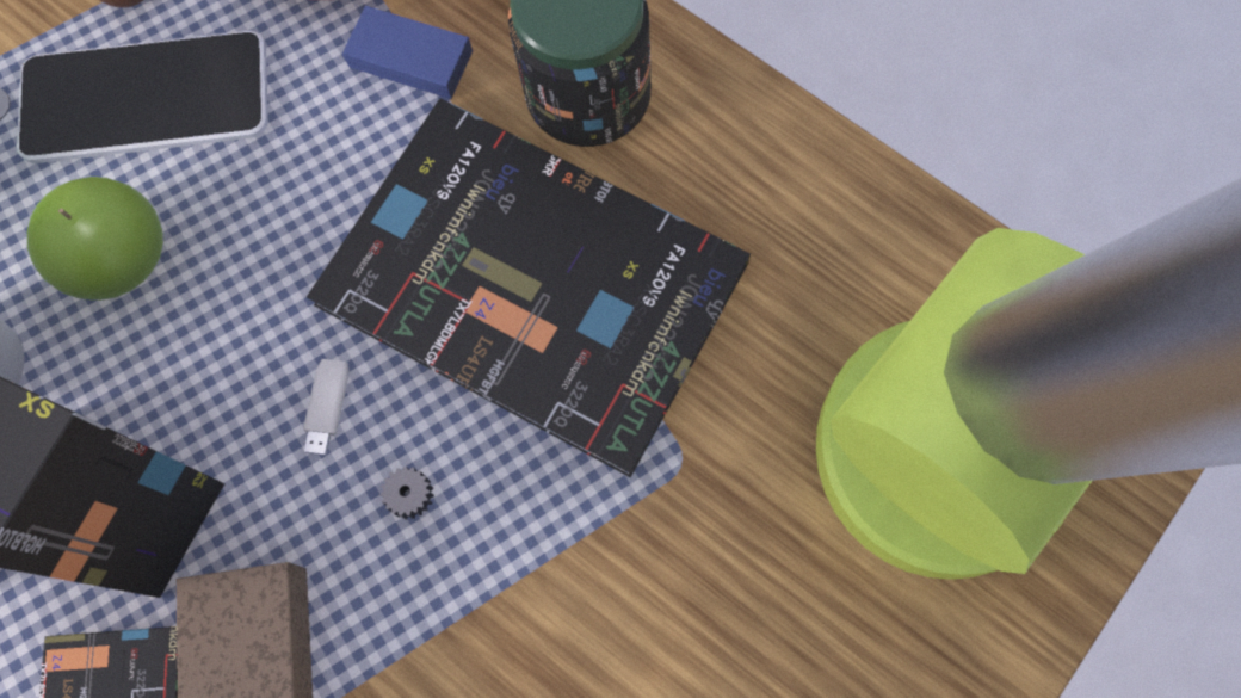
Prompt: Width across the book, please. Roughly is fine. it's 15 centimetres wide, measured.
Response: 15 centimetres

